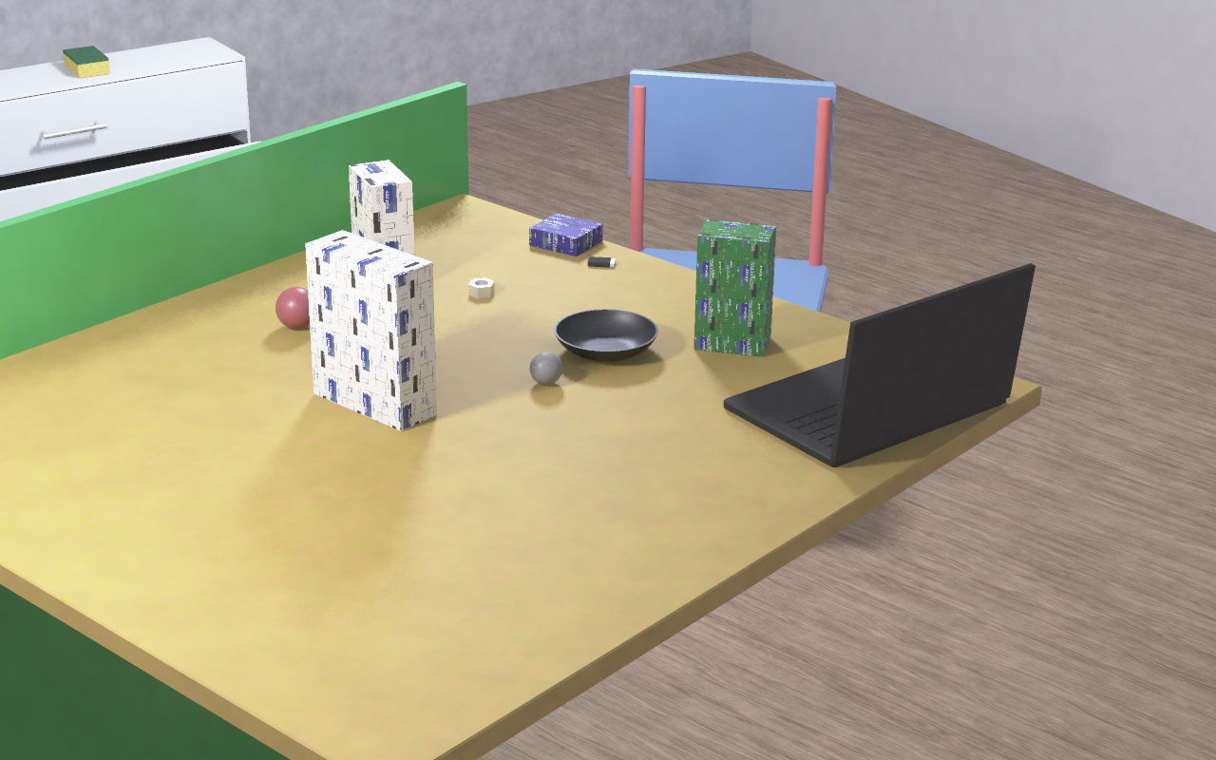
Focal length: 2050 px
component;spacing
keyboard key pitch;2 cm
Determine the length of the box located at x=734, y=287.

17 cm

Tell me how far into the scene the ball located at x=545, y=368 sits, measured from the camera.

259 cm

